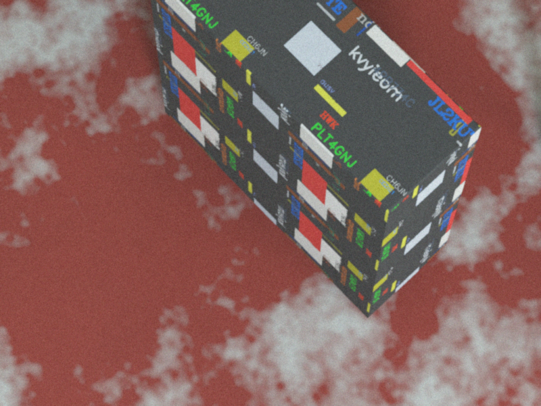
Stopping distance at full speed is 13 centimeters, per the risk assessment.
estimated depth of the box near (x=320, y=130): 106 centimeters
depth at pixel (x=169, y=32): 114 centimeters
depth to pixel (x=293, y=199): 119 centimeters
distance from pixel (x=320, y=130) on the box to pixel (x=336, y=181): 4 centimeters
